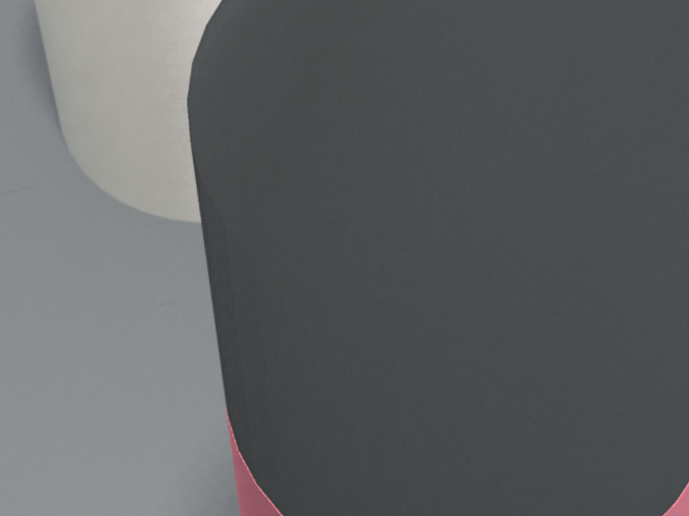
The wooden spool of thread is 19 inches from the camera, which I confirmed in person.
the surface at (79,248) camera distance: 23.7 inches
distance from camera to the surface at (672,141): 11.9 inches
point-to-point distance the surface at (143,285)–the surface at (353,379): 11 inches
